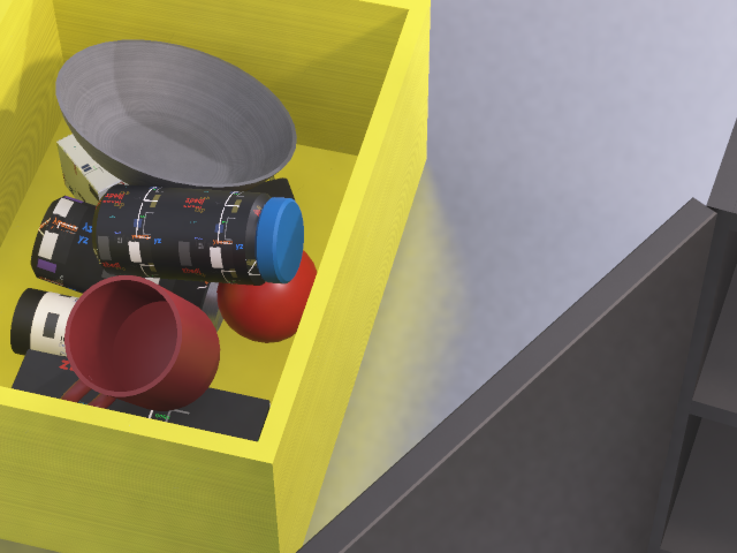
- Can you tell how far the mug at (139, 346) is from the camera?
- Looks like 1.28 metres.
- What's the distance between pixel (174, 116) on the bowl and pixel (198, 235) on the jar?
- Straight line: 0.19 metres.
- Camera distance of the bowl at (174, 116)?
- Depth: 1.46 metres.
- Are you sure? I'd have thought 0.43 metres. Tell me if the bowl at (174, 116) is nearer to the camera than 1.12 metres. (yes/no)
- no
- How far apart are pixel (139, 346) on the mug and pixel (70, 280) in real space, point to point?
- That's roughly 0.14 metres.
